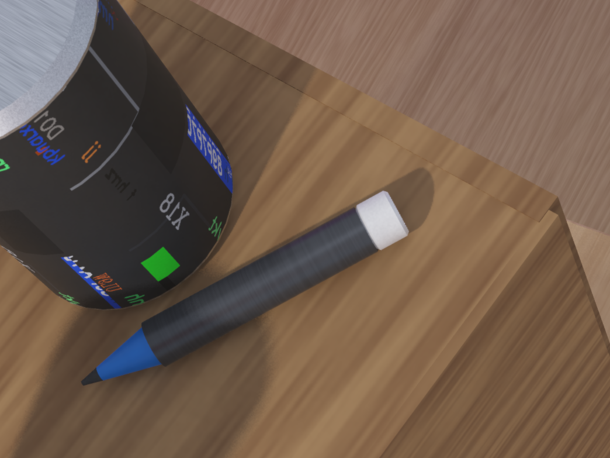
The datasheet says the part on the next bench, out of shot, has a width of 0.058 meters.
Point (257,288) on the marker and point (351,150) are 0.06 meters apart.
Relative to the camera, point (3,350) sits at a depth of 0.47 meters.
